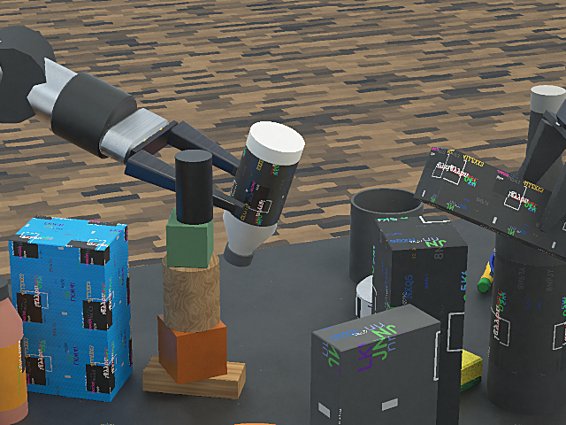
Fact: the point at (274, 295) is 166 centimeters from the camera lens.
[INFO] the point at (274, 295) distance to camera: 166 centimeters.
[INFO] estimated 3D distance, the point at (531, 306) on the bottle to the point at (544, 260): 5 centimeters.
